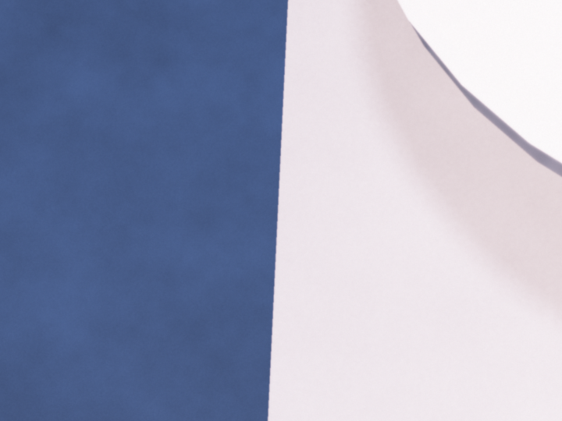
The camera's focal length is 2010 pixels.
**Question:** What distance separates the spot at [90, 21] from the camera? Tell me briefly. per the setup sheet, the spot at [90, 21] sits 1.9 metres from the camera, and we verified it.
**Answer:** 1.9 metres from the camera.

